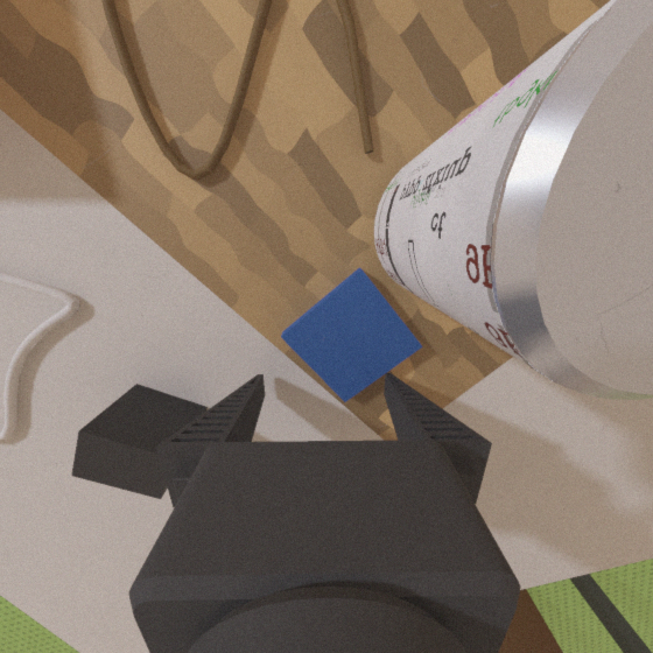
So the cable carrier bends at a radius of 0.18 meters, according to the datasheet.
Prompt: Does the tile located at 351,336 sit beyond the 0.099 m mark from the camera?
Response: Yes

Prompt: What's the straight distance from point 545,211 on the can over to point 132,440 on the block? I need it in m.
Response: About 0.184 m

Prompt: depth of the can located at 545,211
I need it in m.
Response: About 0.038 m

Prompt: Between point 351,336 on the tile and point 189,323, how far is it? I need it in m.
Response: About 0.099 m

